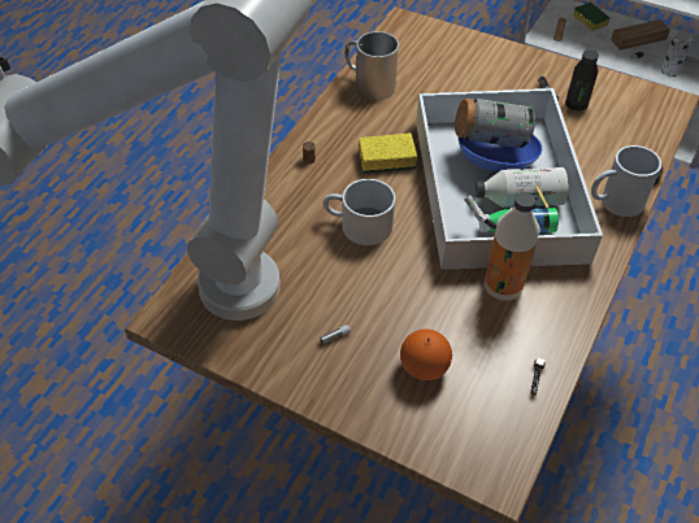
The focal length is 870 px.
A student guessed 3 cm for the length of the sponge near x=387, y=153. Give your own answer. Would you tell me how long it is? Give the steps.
Distance ≈ 165.2 cm
Edges: (360, 155), (414, 150)
Size in pixels = √((414 − 360)² + (155 − 150)²) = 54 px
Actual size = distance × size in pixels ÷ focal length = 165.2 × 54 ÷ 870 = 10.3 cm
